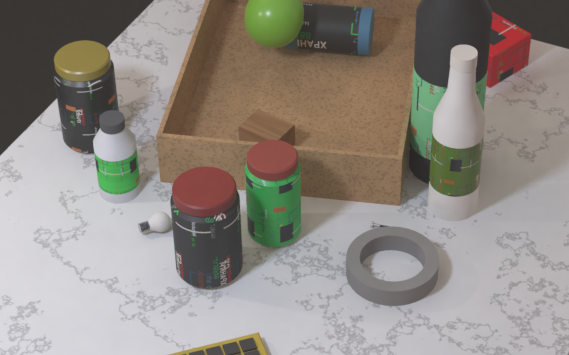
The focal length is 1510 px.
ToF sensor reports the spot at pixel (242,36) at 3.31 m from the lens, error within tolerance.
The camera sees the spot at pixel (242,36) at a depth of 3.31 m.
